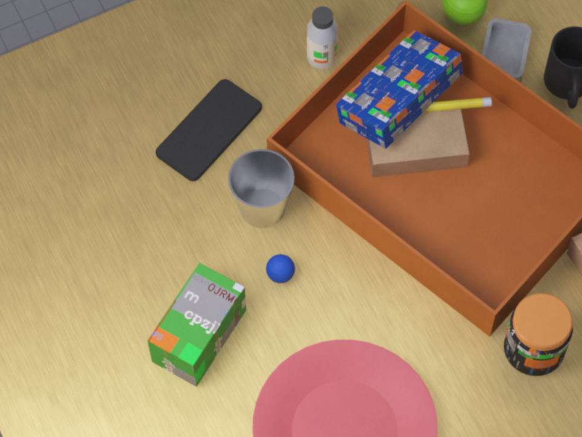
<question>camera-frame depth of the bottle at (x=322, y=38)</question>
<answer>2.43 m</answer>
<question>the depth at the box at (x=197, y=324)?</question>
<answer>2.24 m</answer>
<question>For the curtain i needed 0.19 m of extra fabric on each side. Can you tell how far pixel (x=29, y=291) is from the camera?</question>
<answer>2.35 m</answer>
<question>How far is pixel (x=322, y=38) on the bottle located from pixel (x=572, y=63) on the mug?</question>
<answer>0.37 m</answer>
